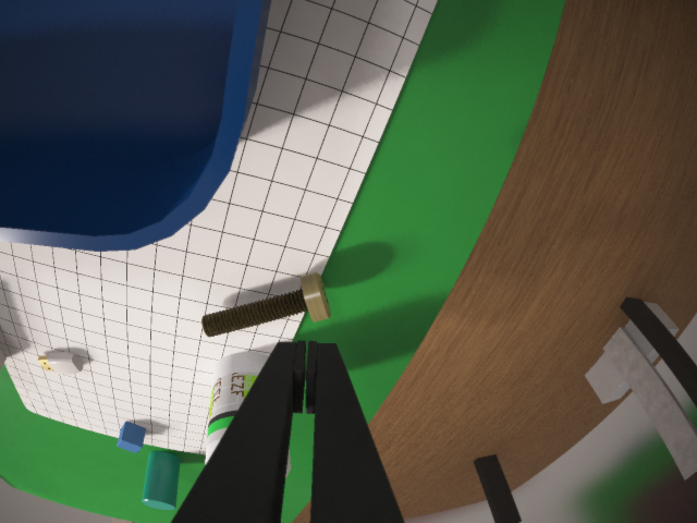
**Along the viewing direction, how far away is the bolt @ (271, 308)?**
15.9 cm

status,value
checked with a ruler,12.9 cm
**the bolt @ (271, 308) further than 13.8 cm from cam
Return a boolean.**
false

